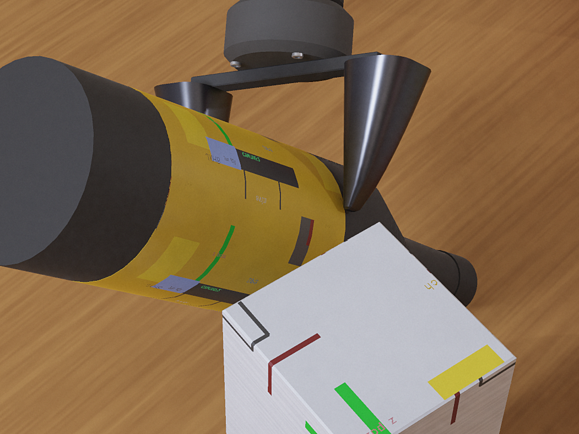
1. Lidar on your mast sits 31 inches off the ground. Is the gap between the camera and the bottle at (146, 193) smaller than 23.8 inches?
Yes
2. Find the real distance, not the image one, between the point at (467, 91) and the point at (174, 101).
10.4 inches
